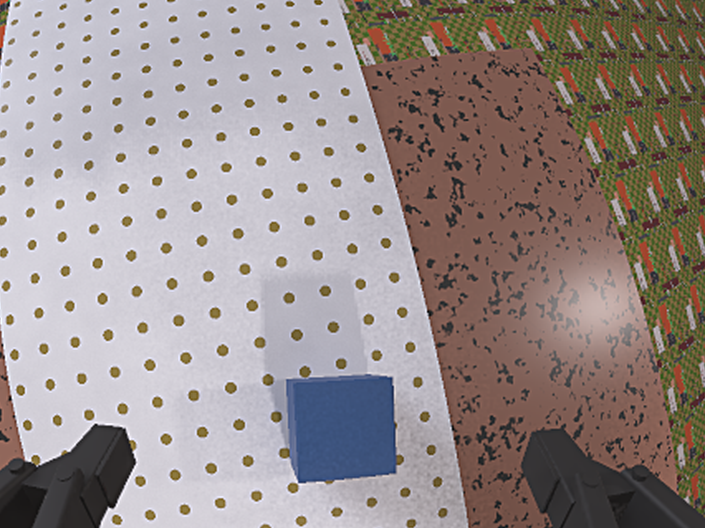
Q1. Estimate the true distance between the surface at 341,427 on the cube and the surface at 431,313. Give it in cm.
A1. 8.4 cm

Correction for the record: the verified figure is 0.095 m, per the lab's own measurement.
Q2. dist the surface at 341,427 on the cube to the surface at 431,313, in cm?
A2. 9.5 cm

